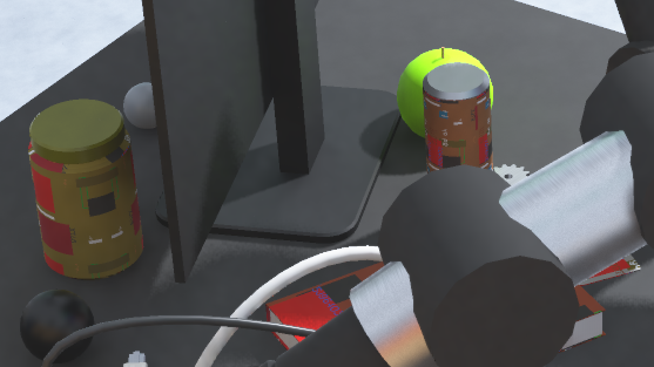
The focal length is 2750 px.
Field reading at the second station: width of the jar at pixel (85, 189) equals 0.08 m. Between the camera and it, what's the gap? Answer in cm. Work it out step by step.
Actual size ~ 8.0 cm (given)
Edges: (35, 197), (135, 182)
Apparent size = sqrt((135 - 35)**2 + (197 - 182)**2) = 101 px
Depth = focal length * actual size / apparent size = 2750 * 8.0 / 101 = 217.8 cm
